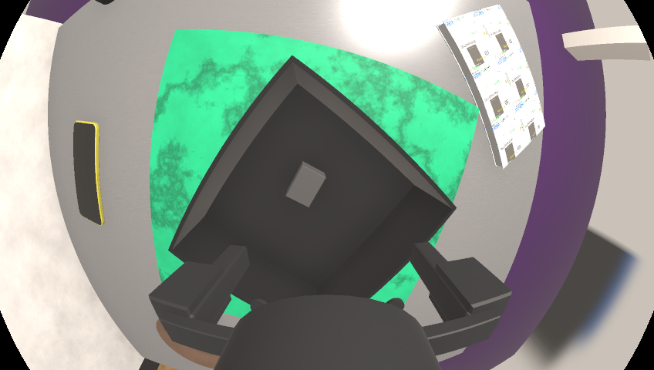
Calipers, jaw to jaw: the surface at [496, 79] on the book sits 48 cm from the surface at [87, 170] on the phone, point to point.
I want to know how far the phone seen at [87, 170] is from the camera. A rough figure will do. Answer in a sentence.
Along the camera's viewing axis, the phone seen at [87, 170] is 15 cm out.
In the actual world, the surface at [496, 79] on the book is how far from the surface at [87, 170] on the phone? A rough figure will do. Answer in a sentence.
The distance from the surface at [496, 79] on the book to the surface at [87, 170] on the phone is 48 cm.
